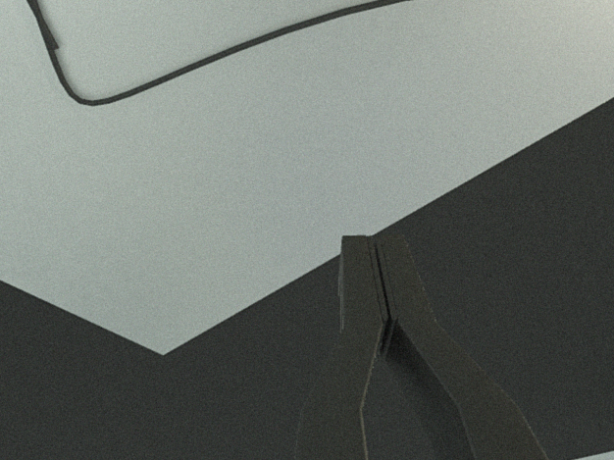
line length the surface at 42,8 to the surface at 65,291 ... 0.355 m
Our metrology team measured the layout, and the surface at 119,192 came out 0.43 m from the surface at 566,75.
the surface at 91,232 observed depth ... 0.446 m
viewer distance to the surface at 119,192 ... 0.408 m
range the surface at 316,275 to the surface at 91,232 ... 1.353 m
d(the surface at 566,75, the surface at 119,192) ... 0.43 m
